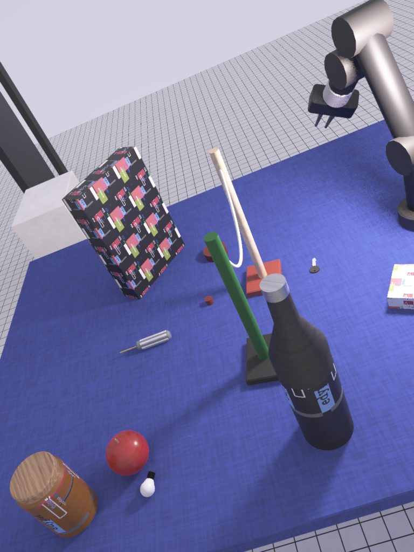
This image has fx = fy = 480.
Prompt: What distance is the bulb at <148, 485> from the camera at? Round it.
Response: 73 cm.

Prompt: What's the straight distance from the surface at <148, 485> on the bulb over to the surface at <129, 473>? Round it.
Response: 4 cm.

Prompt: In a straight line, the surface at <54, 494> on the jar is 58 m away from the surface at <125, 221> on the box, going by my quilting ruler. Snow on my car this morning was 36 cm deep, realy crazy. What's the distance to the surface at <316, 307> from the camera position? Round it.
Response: 91 cm.

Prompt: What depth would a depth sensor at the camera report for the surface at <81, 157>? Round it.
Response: 422 cm.

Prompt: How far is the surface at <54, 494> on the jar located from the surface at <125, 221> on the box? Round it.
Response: It looks closer to 58 cm, so I'd double-check that 58 m.

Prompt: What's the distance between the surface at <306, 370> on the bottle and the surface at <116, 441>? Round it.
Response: 35 cm.

